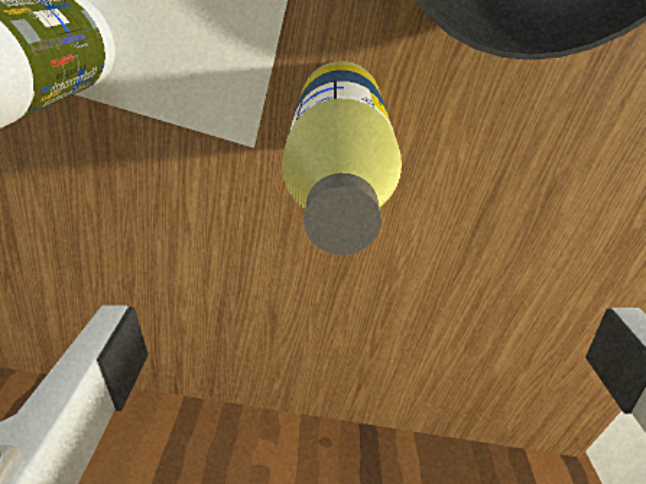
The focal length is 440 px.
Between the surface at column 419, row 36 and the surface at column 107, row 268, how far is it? I'd say 0.331 meters.
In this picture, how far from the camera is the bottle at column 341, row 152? I'd estimate 0.185 meters.
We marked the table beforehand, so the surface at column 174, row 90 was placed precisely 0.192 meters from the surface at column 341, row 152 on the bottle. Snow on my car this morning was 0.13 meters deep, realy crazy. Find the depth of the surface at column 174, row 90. 0.319 meters.
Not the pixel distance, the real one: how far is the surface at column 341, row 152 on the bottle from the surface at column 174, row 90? Straight line: 0.192 meters.
